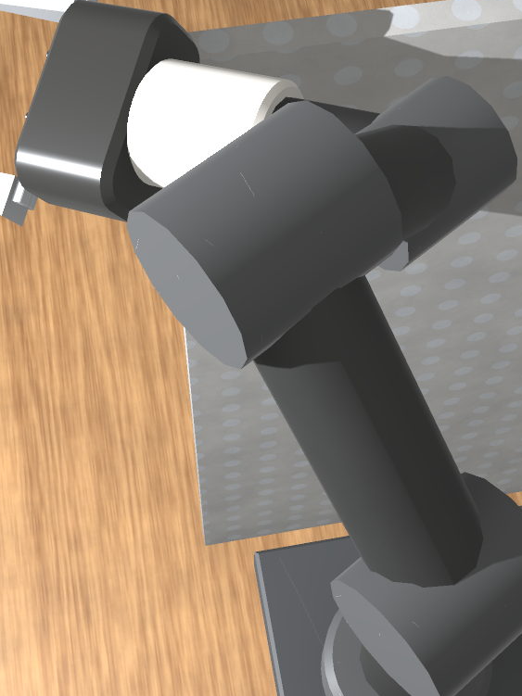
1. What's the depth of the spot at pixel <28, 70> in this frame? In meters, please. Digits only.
1.82
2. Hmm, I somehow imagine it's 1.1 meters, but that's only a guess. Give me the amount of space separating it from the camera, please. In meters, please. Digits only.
1.82
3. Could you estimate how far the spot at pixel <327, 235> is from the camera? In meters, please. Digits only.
0.41
